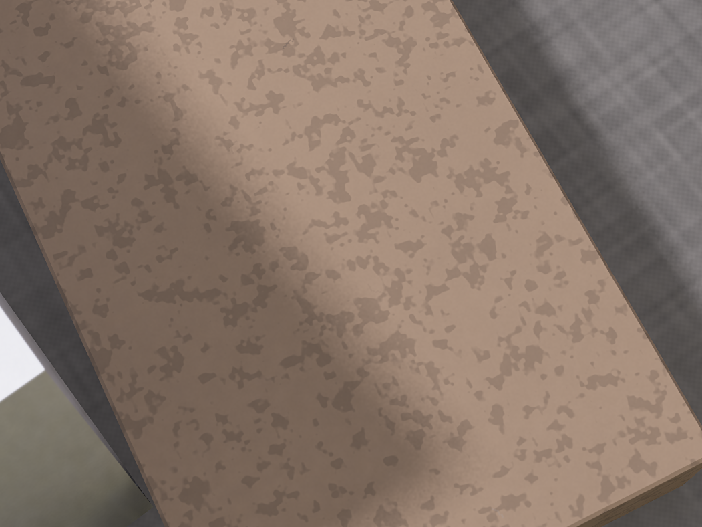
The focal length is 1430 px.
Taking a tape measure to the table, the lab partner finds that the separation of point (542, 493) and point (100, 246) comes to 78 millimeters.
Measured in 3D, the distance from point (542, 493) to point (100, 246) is 78 millimeters.
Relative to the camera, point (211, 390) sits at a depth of 217 millimeters.
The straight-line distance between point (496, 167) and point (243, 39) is 47 millimeters.
